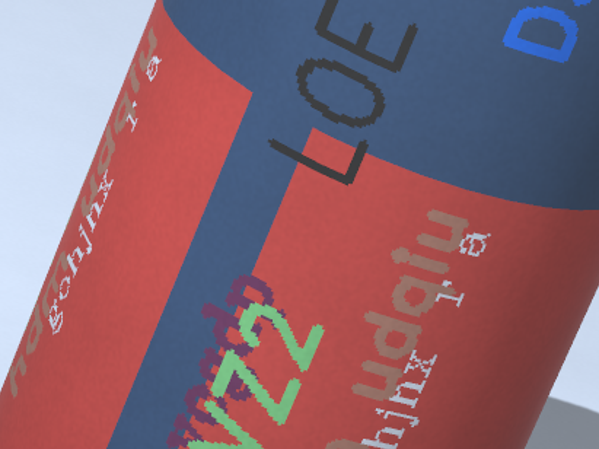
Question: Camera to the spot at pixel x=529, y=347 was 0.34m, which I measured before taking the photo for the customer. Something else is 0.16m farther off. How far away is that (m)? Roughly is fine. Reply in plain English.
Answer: Going by the figure you gave, it's 0.5m.

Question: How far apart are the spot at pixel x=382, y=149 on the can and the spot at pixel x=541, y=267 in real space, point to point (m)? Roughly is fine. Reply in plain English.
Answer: Straight line: 0.02m.

